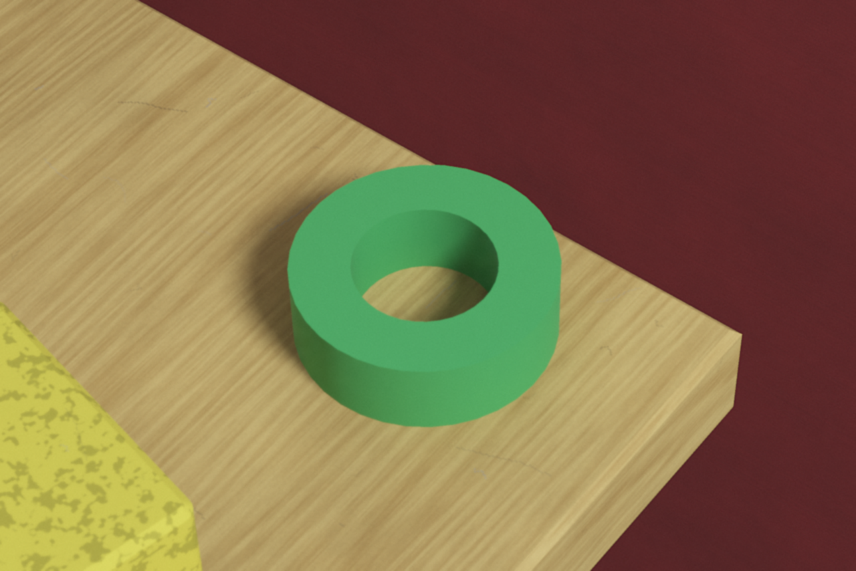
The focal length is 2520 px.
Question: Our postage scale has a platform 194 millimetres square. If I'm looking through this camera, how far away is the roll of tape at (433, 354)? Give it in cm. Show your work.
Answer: Physical span ~ 5.7 cm
Opposite edges: (290, 295), (560, 295)
Span in the image = 560 - 290 = 270 px
Depth = focal length * physical span / span in the image = 2520 * 5.7 / 270 = 53.2 cm
